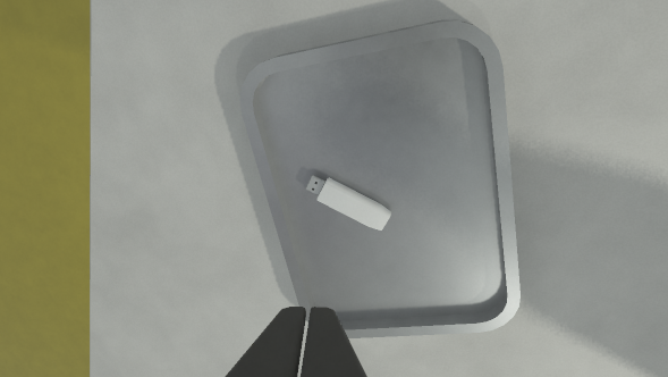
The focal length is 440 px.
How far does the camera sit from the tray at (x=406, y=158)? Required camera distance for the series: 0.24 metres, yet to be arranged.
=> ~0.199 metres
